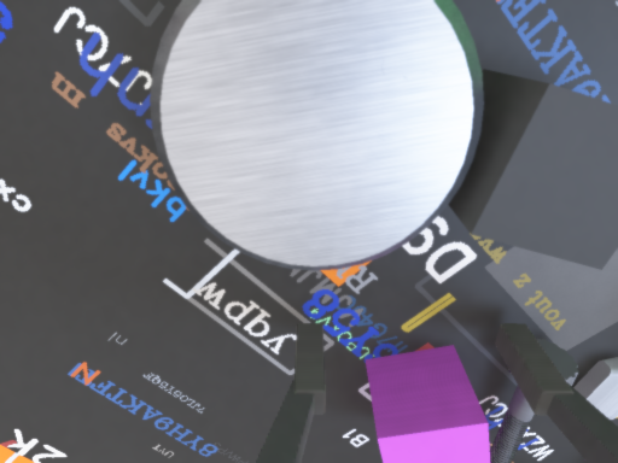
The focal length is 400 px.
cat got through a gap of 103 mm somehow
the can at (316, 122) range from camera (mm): 99
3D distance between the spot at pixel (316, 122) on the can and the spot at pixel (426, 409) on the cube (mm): 115
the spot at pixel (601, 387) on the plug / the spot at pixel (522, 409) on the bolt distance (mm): 37
